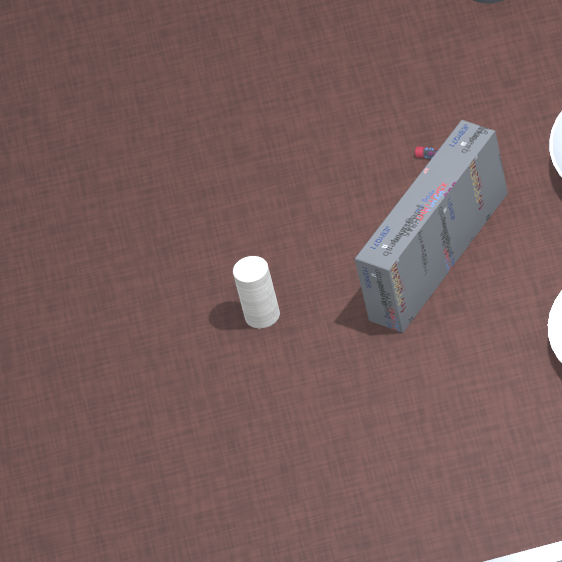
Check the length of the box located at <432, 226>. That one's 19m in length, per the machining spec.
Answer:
Roughly 0.2m. The 19m figure must have the wrong number or unit.
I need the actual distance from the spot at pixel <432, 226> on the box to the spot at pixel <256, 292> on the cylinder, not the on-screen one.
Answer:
0.17m.
